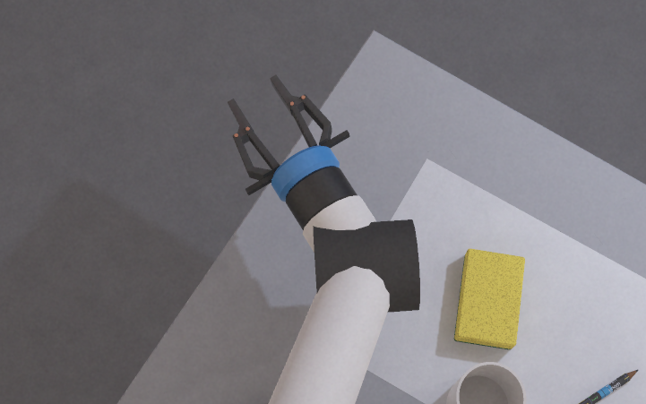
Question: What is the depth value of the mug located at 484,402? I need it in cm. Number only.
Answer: 116

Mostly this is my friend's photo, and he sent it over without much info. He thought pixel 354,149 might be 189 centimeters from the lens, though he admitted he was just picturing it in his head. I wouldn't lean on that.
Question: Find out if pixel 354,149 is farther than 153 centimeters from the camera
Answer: nope

